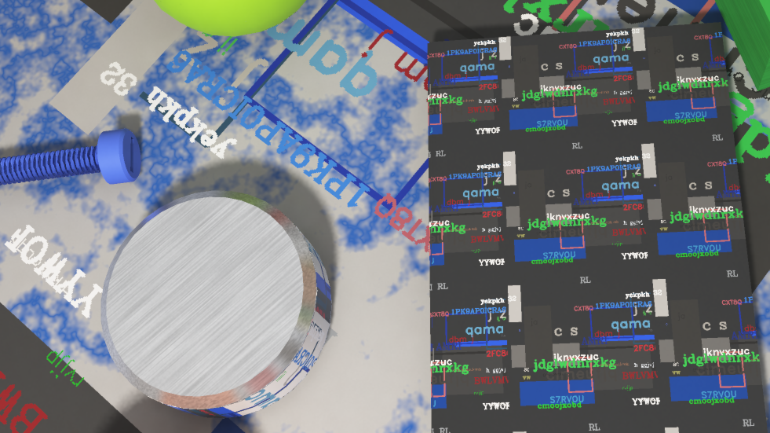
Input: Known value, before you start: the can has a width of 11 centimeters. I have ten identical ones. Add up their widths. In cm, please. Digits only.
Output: 110
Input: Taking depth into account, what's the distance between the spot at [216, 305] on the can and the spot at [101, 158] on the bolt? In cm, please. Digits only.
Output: 11.7
